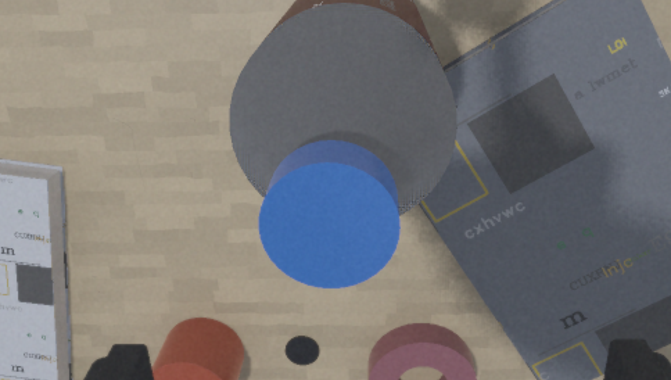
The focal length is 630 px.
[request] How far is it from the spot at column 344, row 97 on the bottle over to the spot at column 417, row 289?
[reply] 24.9 cm
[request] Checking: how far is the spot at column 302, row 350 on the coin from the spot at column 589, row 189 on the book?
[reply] 20 cm
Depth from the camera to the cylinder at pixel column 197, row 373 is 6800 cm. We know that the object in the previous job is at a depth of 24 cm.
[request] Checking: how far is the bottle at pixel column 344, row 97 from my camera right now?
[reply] 15.6 cm
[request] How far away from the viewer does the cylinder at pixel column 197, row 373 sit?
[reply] 6800 cm can't be right. It looks like about 36.7 cm.
